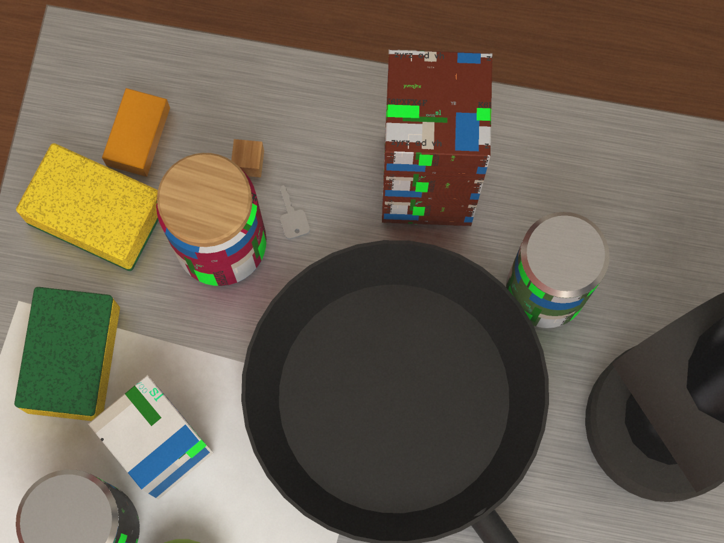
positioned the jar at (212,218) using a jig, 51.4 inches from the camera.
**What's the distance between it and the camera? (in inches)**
51.4 inches

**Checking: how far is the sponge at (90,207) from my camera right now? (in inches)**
around 56.2 inches

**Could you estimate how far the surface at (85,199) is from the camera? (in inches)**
around 56.3 inches

